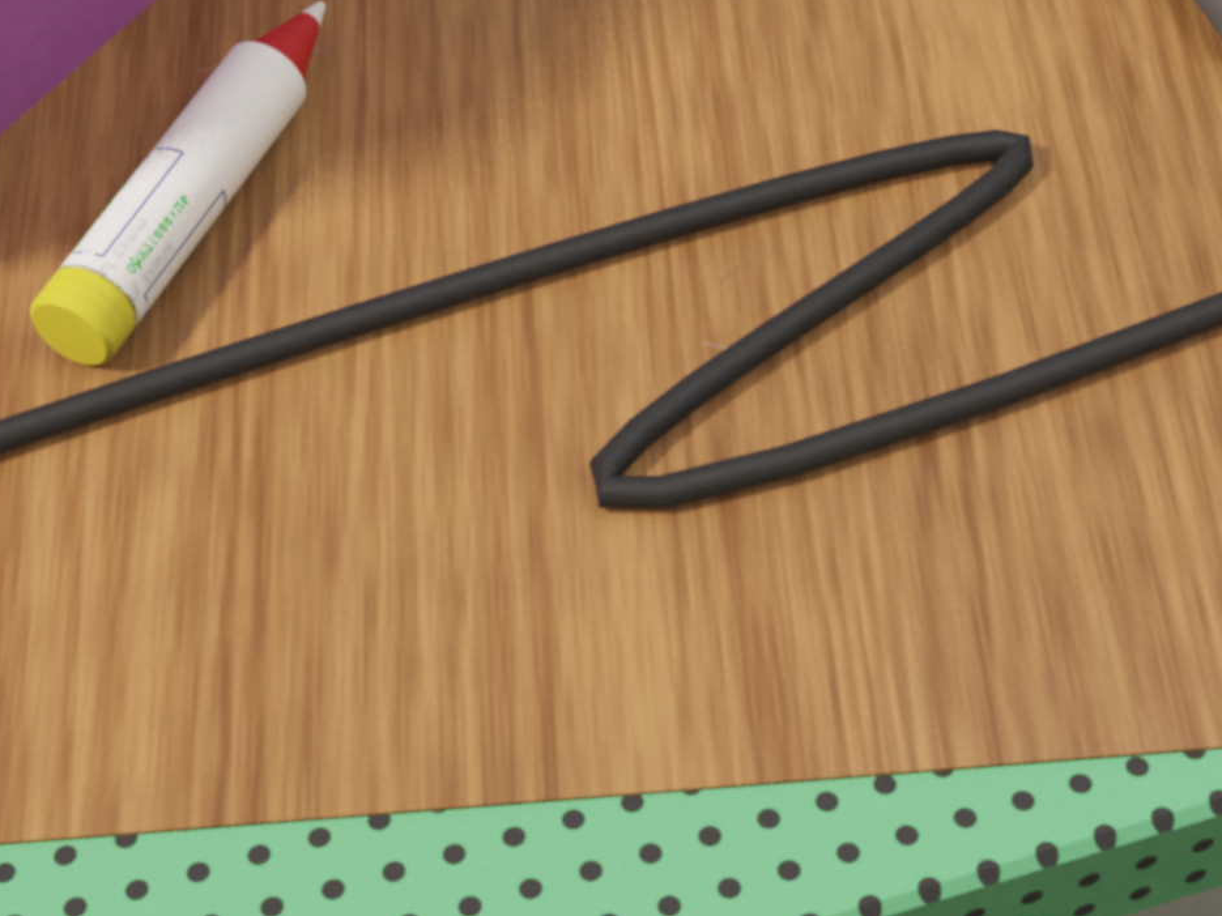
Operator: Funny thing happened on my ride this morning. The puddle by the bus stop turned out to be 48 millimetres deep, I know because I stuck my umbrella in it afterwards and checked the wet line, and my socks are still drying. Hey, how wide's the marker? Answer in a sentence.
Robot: Width-wise, the marker comes in at 17 millimetres.
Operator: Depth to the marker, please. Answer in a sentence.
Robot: The marker sits 513 millimetres from the camera.
